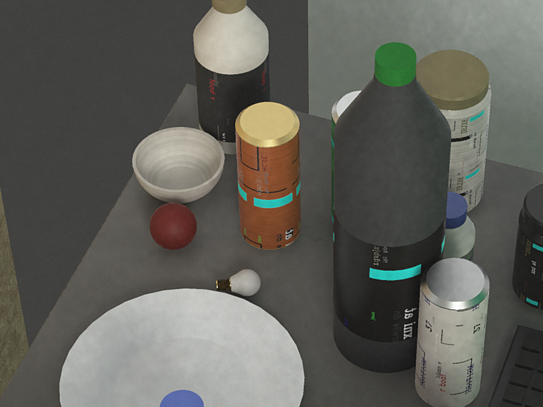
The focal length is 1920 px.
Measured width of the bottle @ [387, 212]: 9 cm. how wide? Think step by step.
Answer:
Real size = 9.0 cm (as stated)
So the width is 9.0 cm.
